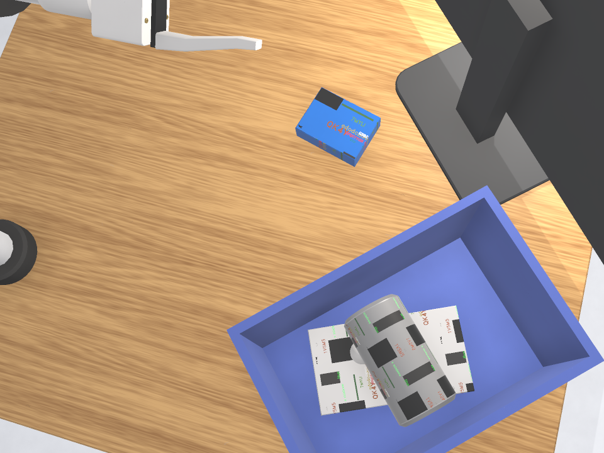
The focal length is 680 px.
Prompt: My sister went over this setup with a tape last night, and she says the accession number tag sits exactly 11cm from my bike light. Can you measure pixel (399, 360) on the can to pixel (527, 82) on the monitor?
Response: roughly 32.1cm

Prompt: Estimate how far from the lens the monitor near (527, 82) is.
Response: roughly 71.6cm

